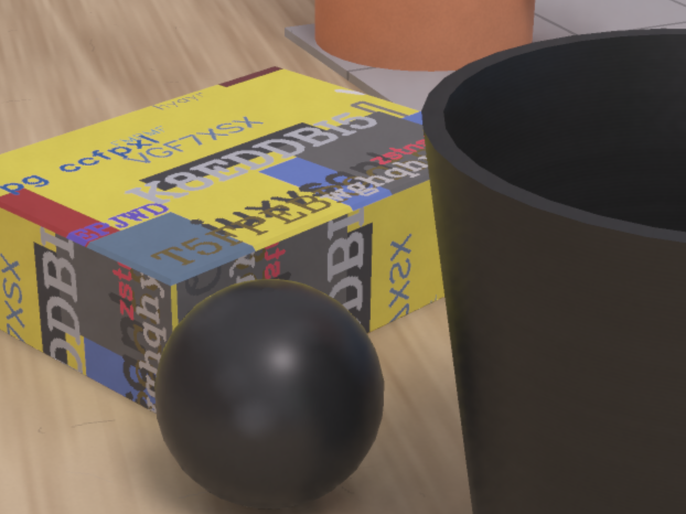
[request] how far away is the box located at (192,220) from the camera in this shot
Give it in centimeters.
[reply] 31.2
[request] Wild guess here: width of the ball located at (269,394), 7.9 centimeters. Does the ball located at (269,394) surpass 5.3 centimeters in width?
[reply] No.
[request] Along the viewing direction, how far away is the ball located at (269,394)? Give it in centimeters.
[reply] 25.5
